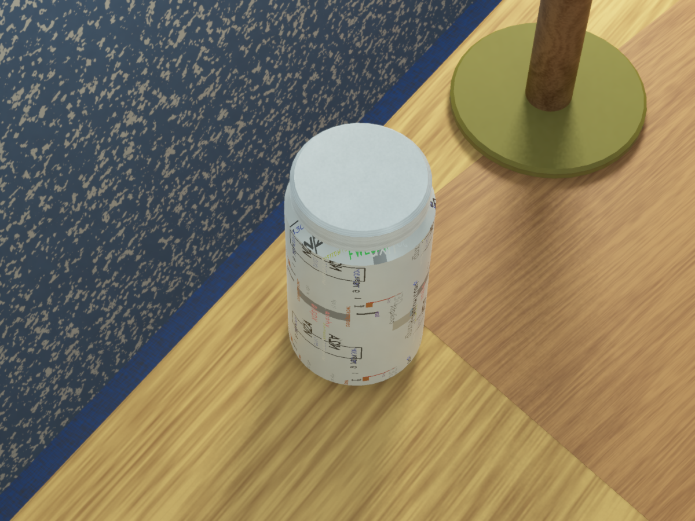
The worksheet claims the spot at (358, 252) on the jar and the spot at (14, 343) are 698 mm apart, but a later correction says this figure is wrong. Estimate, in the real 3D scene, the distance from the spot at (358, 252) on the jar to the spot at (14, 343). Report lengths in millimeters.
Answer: 672
